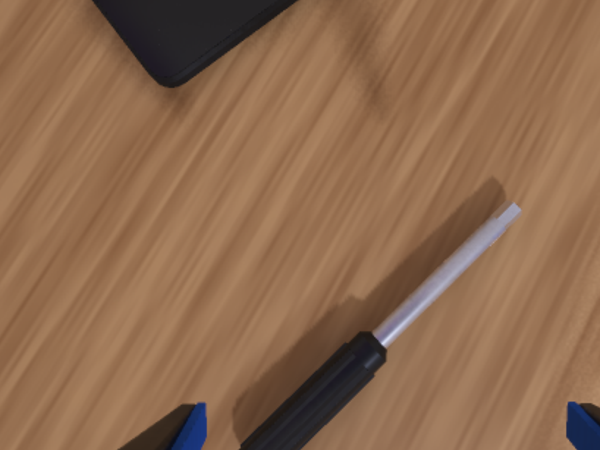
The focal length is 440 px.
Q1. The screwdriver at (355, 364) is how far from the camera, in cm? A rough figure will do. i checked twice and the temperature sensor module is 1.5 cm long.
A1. 16 cm

